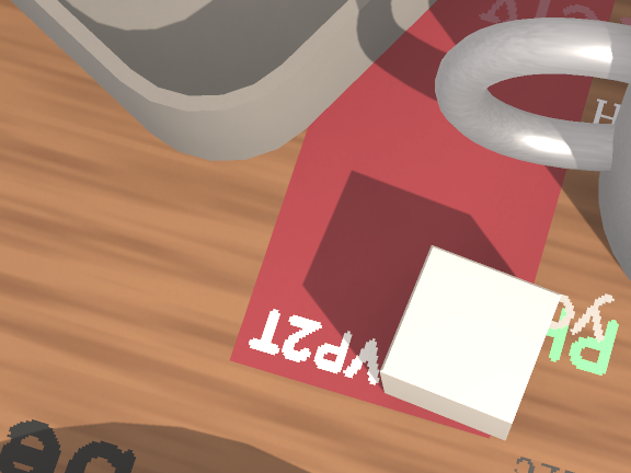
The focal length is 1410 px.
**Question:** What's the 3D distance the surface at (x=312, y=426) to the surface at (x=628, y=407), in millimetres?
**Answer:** approx. 68 mm

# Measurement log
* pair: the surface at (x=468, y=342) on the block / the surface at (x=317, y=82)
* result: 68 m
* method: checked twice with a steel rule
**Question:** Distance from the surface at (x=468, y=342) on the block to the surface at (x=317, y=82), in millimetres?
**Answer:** I think there's been a mix-up: it looks like 68 mm, not 68 m.

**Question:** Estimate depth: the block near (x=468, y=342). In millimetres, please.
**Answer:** approx. 276 mm

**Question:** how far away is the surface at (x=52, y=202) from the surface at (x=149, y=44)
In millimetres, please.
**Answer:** approx. 42 mm

